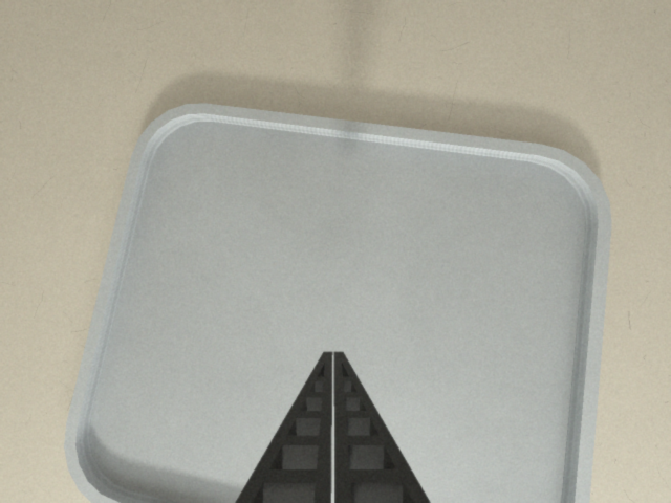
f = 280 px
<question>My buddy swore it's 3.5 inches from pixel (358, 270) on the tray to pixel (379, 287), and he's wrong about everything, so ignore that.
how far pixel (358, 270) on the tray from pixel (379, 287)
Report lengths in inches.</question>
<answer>approx 0.7 inches</answer>
